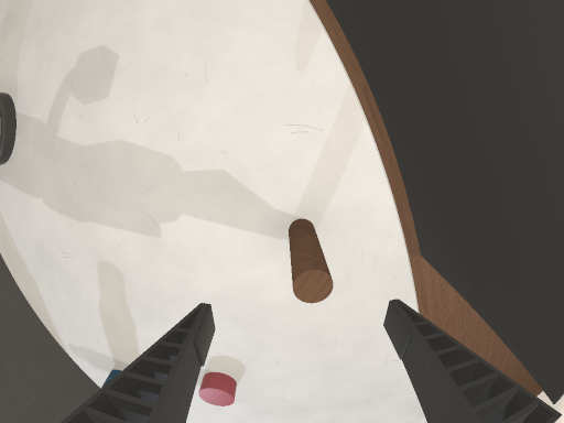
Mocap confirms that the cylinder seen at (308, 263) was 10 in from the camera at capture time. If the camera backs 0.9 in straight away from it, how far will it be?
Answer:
10.9 in
